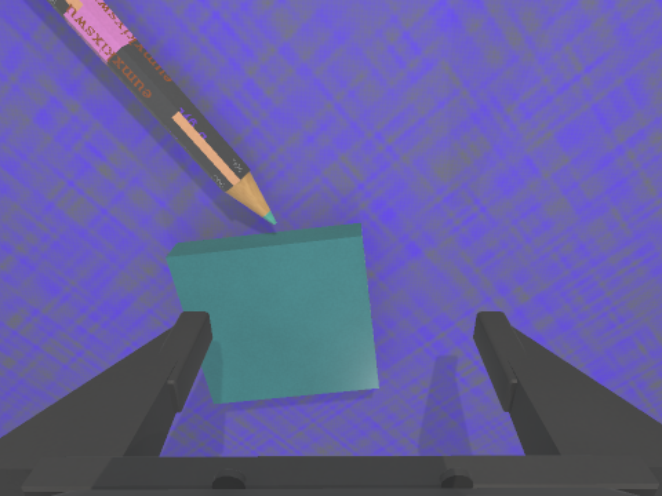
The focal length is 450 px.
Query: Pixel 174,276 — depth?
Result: Around 0.134 m
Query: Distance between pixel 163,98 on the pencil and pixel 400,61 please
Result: Around 0.06 m
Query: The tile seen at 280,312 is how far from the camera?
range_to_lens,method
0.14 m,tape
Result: 0.14 m
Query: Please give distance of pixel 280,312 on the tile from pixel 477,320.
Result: Around 0.059 m
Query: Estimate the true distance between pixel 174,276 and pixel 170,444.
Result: Around 0.084 m
